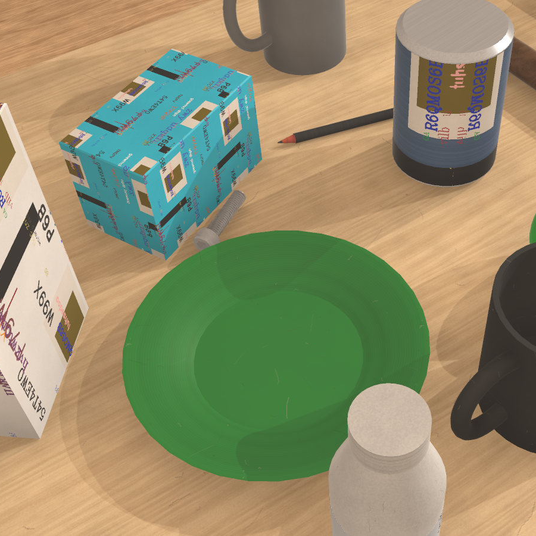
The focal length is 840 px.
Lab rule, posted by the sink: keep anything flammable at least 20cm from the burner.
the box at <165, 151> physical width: 9.8cm
